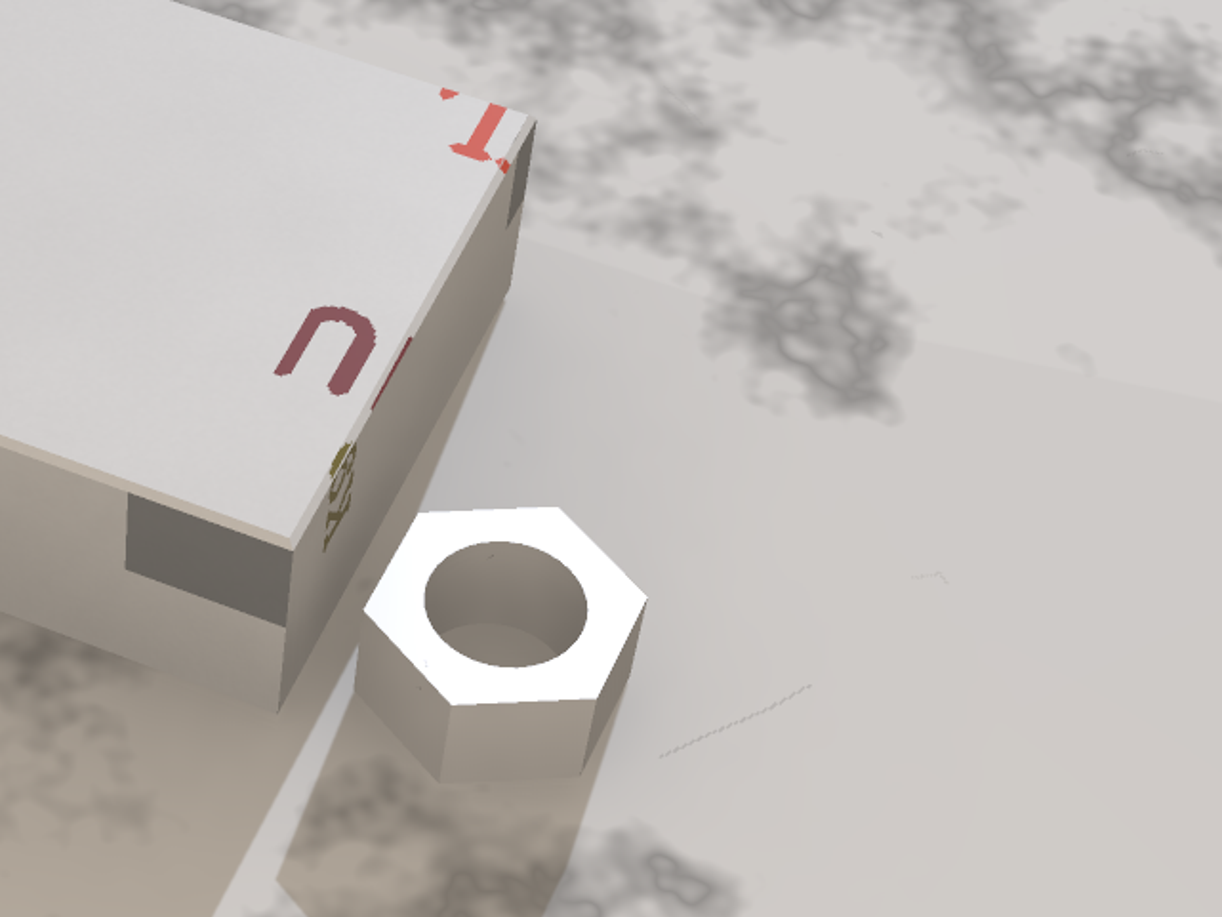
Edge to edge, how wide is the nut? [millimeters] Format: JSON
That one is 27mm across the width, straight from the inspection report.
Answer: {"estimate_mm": 27}
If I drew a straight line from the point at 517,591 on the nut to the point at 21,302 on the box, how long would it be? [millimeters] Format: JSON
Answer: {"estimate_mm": 60}
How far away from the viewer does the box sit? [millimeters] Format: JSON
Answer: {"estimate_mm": 358}
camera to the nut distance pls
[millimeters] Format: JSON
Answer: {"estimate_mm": 364}
